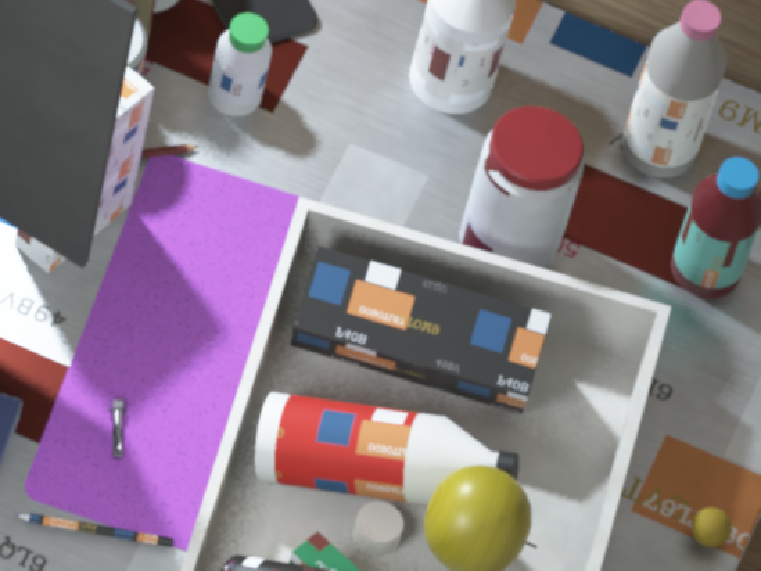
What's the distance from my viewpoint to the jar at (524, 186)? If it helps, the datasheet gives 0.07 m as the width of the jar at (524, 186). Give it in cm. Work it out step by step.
Real span = 7.0 cm (from the question)
Endpoints: (477, 168), (574, 197)
Span in the image = sqrt((574 - 477)^2 + (197 - 168)^2) = 101 px
Focal length ≈ 6110 px
Depth = focal length * real span / span in the image = 6110 * 7.0 / 101 = 423.5 cm
